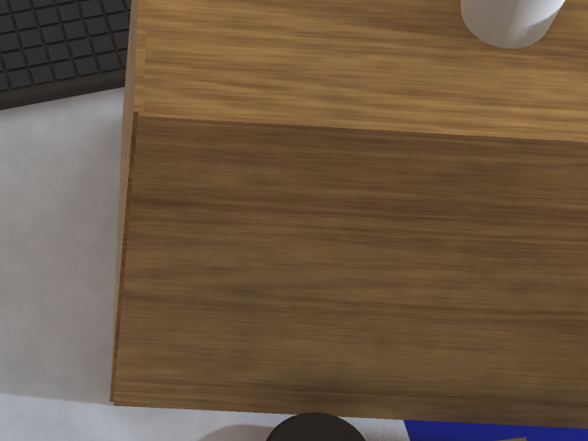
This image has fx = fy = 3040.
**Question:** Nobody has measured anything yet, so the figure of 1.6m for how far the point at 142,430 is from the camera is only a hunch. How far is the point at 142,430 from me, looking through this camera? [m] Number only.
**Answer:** 2.4

